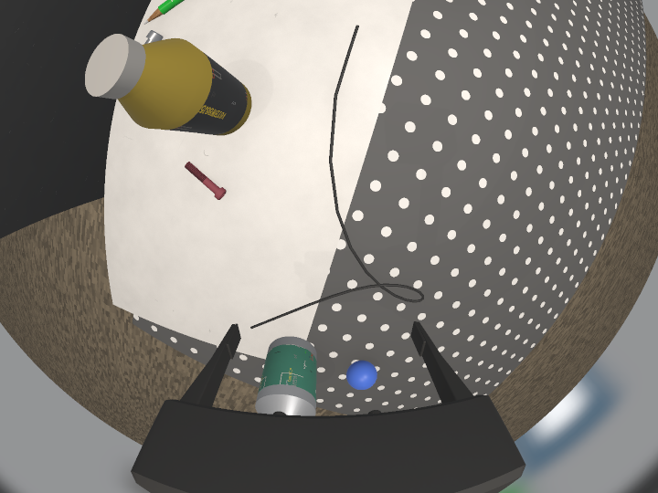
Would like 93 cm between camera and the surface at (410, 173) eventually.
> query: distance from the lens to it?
Roughly 23.2 cm from the viewpoint.
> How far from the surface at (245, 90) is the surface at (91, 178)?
Looks like 56.5 cm.
